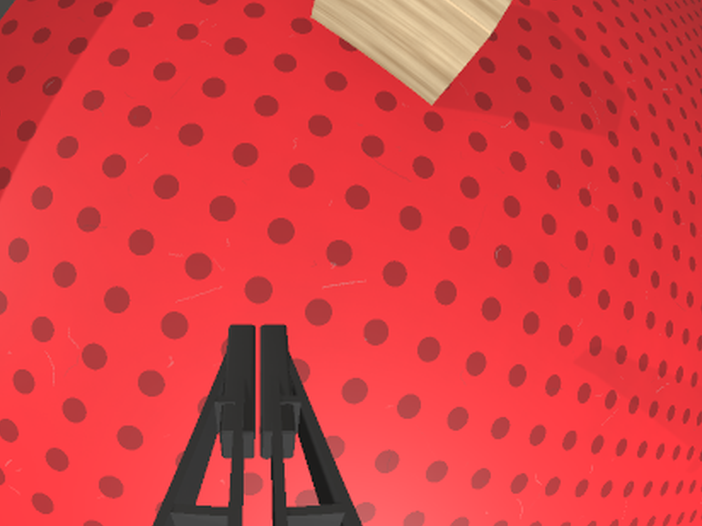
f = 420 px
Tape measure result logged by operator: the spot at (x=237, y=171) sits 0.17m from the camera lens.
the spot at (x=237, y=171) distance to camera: 0.17m
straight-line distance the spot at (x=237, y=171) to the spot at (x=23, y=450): 0.16m
